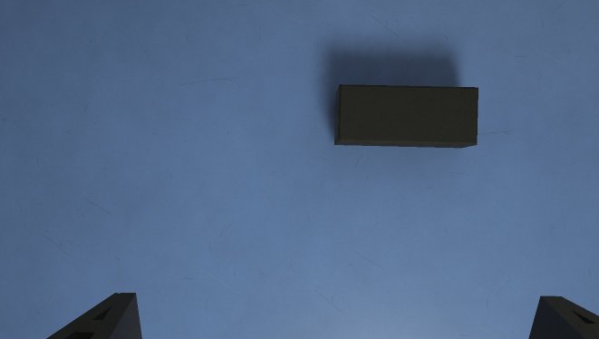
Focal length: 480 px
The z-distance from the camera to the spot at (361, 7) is 0.301 m.
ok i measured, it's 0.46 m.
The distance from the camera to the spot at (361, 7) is 0.46 m.
